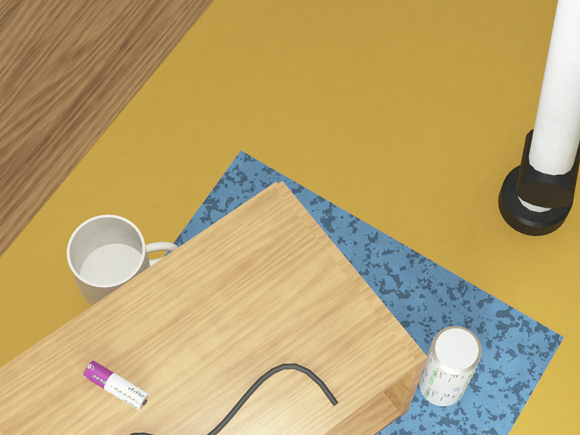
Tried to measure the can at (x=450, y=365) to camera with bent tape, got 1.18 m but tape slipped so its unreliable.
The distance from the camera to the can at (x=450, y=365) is 1.32 m.
